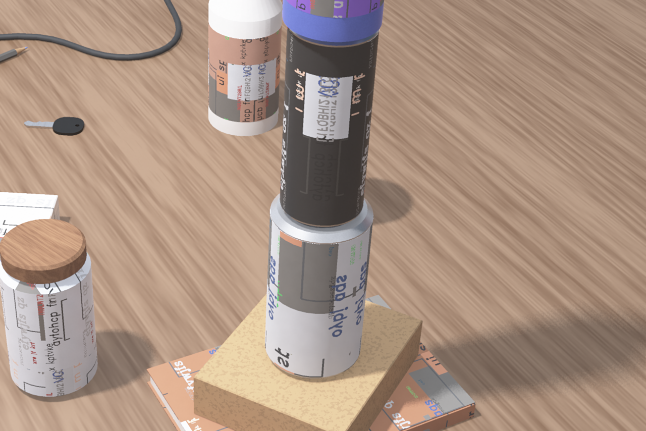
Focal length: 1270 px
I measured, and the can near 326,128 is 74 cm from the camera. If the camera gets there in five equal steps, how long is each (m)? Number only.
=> 0.148
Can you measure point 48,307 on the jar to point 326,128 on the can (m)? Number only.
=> 0.236
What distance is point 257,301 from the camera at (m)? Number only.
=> 0.991
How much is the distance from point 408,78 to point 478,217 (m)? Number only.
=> 0.24
